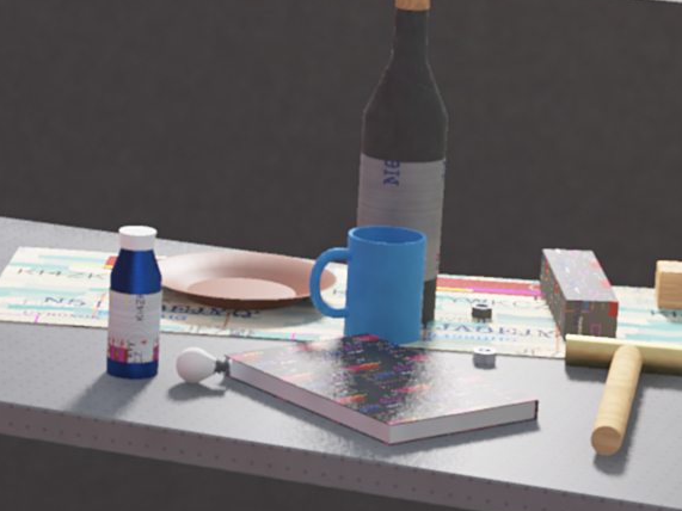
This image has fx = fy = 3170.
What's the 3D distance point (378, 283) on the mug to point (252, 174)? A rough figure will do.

2 ft.

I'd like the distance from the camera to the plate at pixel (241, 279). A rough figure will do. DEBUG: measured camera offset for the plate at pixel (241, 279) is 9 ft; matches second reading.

9 ft.

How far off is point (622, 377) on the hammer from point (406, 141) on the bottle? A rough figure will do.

1 ft.

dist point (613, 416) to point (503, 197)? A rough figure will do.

3 ft.

